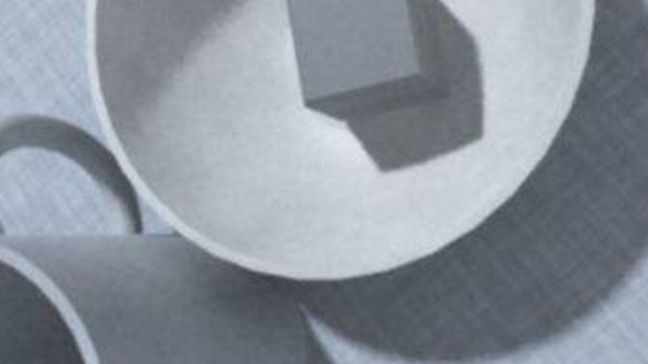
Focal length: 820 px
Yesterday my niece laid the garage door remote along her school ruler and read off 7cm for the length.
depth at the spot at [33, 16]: 32cm
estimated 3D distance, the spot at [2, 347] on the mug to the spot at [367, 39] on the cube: 14cm
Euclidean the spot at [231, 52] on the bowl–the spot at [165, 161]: 5cm
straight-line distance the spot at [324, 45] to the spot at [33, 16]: 14cm
